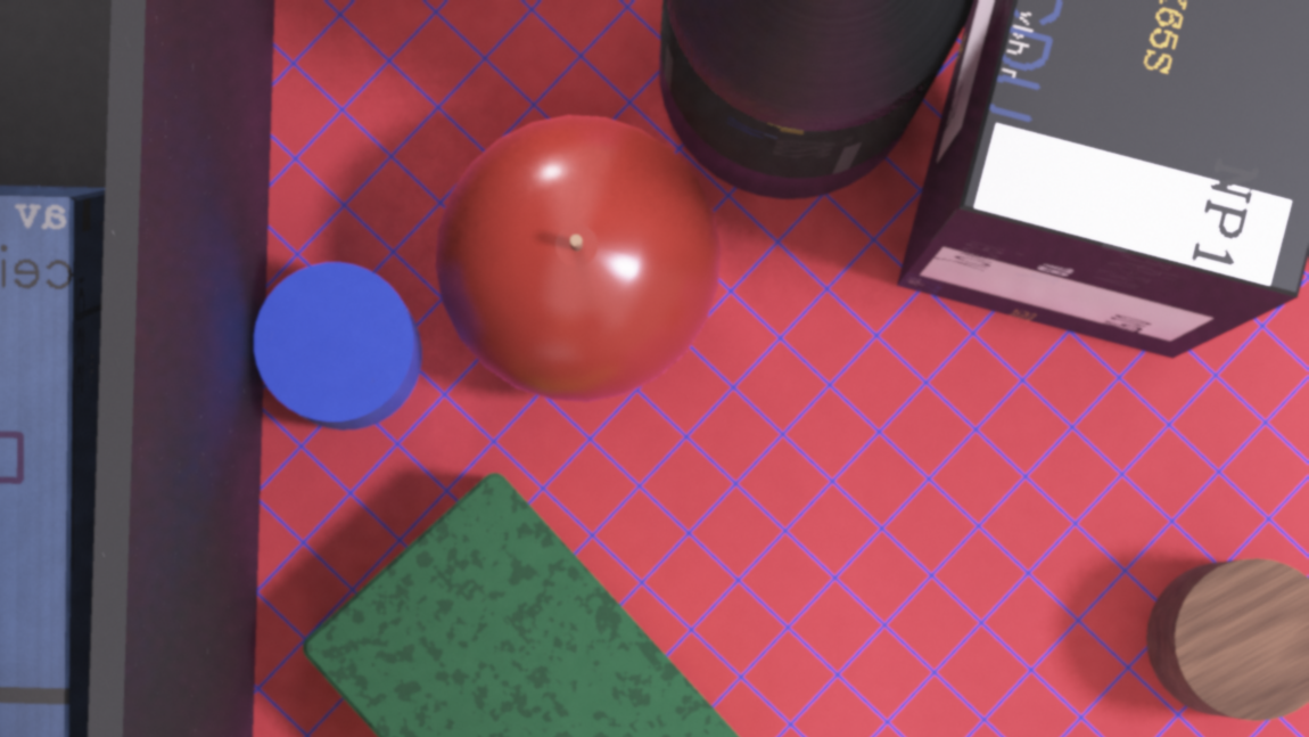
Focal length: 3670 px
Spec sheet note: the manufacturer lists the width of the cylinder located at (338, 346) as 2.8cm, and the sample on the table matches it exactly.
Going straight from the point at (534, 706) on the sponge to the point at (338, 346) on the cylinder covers 6.5cm.
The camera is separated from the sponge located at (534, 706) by 58.7cm.
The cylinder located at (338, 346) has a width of 2.8cm.
